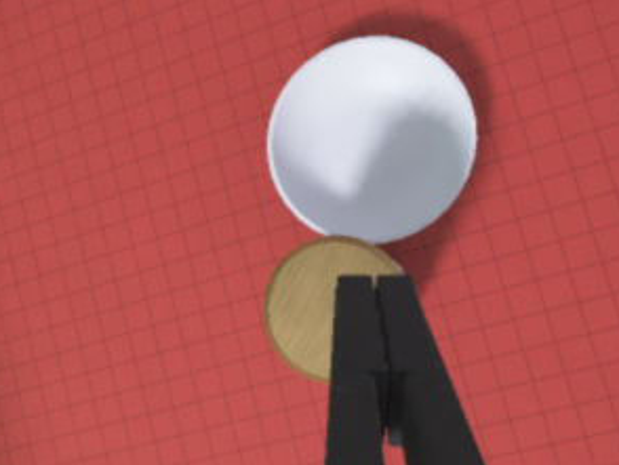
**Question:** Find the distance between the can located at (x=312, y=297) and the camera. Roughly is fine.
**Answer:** The can located at (x=312, y=297) sits about 0.24 meters away.

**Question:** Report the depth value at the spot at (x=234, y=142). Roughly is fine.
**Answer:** Roughly 0.38 meters from the viewpoint.

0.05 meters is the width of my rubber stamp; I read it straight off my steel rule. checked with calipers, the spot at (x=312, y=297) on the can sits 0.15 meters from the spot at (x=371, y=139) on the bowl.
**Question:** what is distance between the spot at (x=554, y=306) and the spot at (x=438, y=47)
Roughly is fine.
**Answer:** Straight line: 0.19 meters.

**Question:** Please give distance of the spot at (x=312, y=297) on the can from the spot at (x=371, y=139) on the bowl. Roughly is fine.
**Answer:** Straight line: 0.15 meters.

